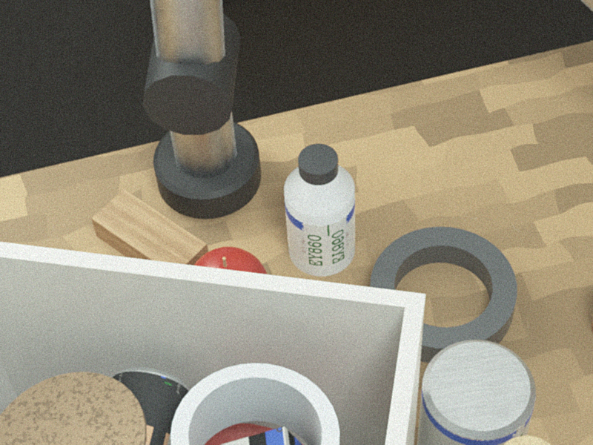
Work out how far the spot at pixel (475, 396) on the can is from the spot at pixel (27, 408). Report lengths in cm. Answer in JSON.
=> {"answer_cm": 28.6}
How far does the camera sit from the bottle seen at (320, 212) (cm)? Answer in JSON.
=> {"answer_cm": 92.8}
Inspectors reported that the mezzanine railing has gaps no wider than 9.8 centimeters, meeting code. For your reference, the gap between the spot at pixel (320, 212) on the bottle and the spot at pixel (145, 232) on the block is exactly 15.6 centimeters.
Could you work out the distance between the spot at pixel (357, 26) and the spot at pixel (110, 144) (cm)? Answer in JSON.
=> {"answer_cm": 49.8}
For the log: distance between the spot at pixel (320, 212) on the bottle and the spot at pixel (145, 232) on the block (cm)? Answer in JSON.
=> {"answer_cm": 15.6}
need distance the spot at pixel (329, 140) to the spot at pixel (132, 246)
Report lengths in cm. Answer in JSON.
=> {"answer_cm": 20.6}
